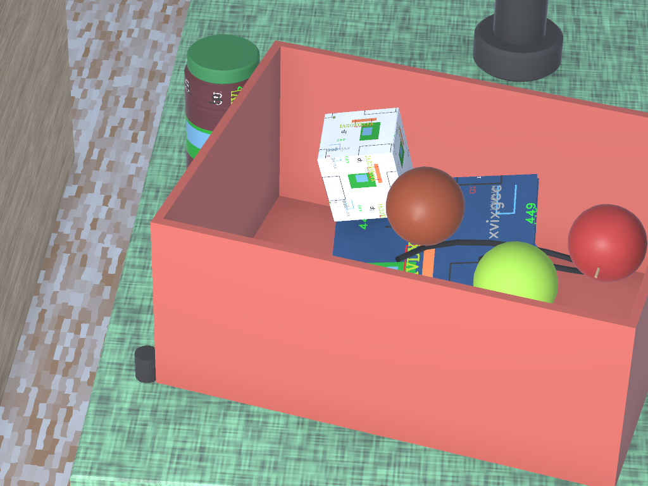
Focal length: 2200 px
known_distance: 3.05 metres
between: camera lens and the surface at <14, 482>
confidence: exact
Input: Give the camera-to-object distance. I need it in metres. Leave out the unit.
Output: 3.05
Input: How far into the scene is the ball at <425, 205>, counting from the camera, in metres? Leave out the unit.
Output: 1.82
